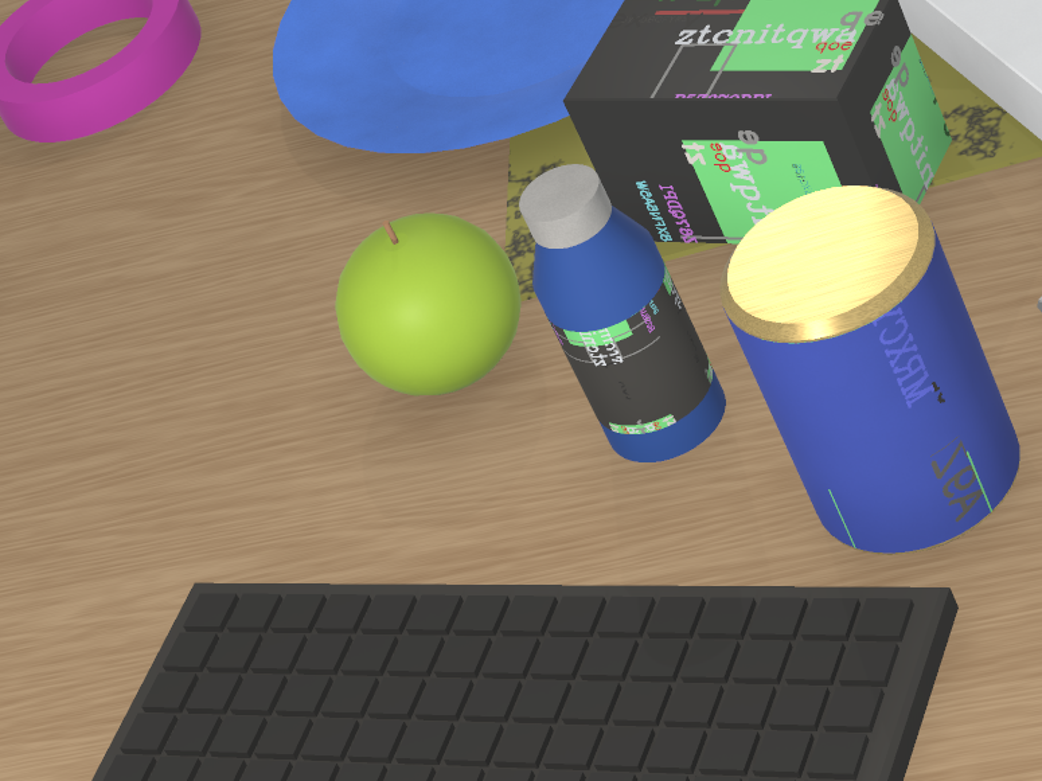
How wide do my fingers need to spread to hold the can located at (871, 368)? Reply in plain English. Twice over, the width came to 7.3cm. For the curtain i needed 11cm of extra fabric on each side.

You said it's 7.3cm.

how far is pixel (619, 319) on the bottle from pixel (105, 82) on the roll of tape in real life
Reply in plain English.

I get 42.4cm.

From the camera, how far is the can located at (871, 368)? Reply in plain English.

Depth: 110.4cm.

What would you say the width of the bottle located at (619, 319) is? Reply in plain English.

4.6cm wide.

